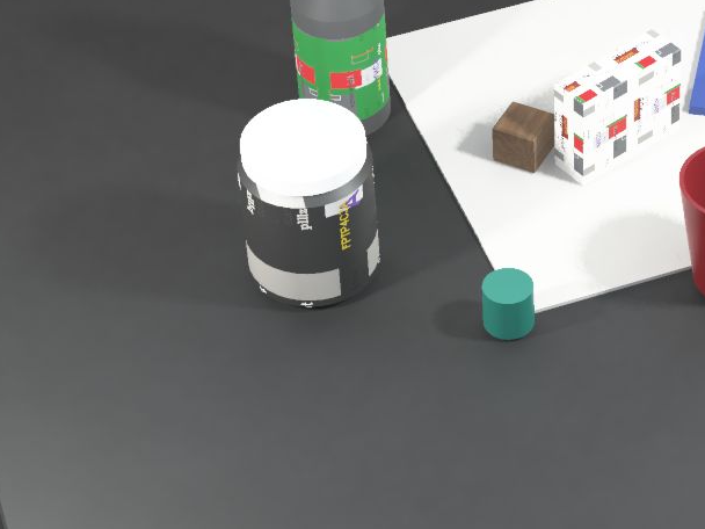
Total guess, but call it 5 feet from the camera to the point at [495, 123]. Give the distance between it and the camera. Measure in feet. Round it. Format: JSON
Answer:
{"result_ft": 6}
